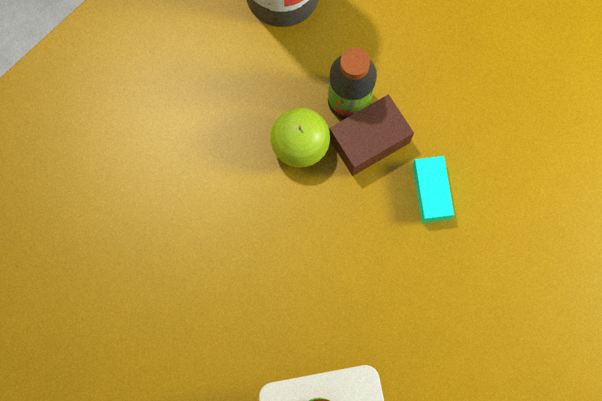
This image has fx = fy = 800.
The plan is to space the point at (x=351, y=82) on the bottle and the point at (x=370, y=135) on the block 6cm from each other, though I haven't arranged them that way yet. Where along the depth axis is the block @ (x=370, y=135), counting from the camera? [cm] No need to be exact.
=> 88cm.
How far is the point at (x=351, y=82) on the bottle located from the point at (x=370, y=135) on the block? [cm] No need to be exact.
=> 7cm.
